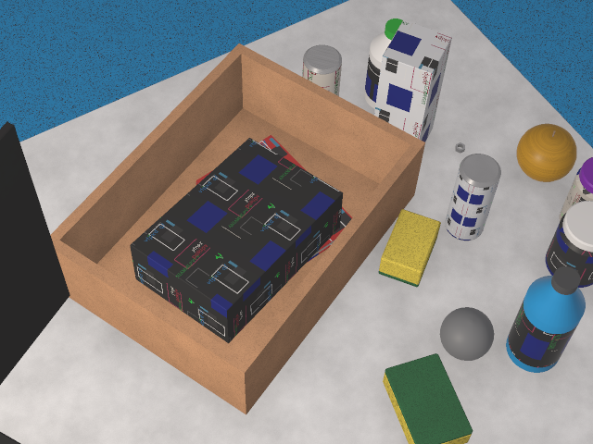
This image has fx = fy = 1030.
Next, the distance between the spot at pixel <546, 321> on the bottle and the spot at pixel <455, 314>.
12.2 cm or so.

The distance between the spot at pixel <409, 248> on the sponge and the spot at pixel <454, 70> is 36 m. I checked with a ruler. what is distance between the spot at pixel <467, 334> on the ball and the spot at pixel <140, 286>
My estimate is 42.6 cm.

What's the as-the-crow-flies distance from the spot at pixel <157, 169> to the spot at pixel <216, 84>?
Estimated: 14.1 cm.

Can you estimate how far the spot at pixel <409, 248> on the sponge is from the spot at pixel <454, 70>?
About 36 cm, going by the photo. Is 36 m a typo?

